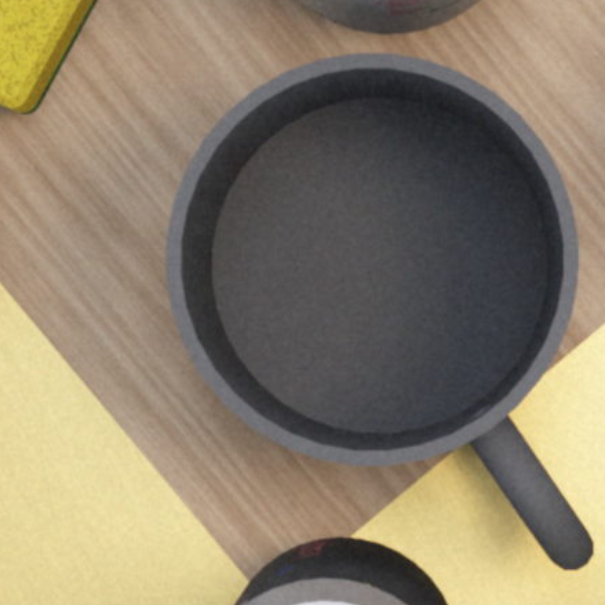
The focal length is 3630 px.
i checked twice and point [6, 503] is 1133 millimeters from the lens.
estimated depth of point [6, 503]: 1133 millimeters
